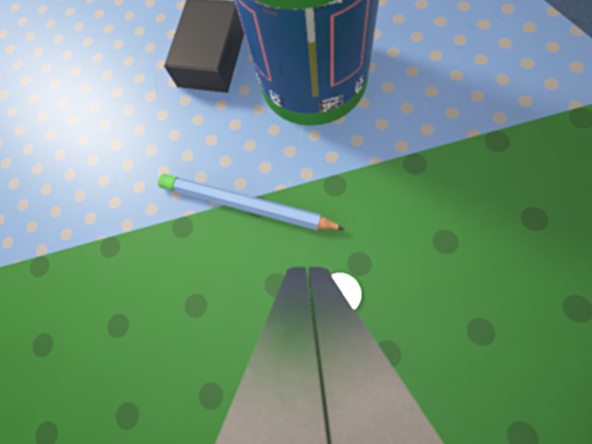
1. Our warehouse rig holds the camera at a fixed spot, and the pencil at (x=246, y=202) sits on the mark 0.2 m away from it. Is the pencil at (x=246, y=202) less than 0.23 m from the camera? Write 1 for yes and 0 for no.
1
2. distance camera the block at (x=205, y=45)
The camera is 0.21 m from the block at (x=205, y=45).
